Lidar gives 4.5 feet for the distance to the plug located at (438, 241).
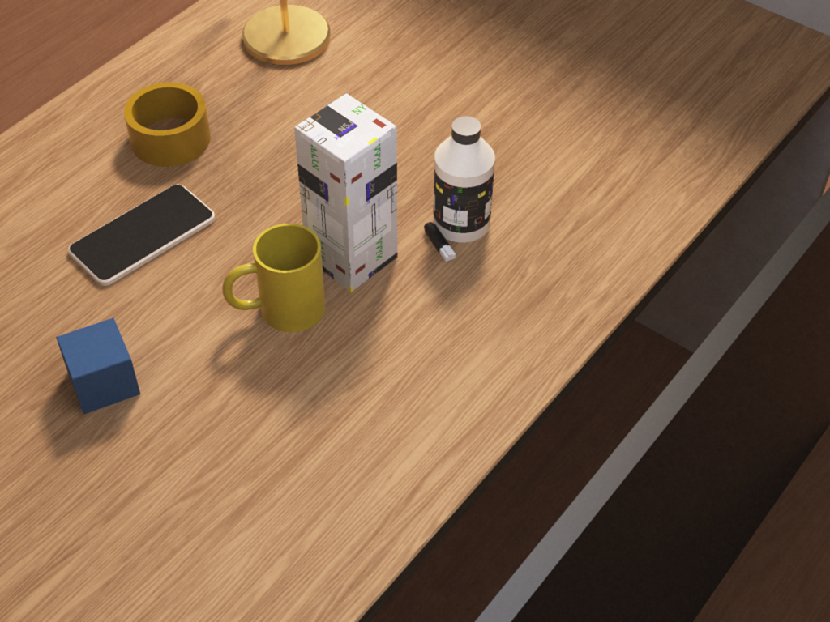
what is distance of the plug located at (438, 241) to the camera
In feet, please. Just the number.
4.5
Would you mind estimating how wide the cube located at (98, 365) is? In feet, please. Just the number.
0.2
